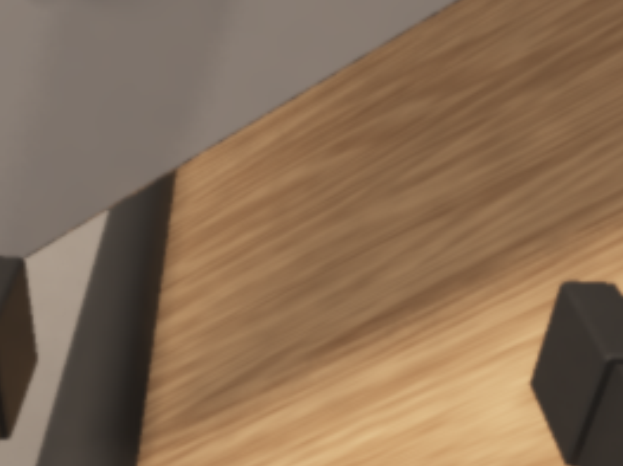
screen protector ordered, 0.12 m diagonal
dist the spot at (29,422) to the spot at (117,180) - 1.368 m
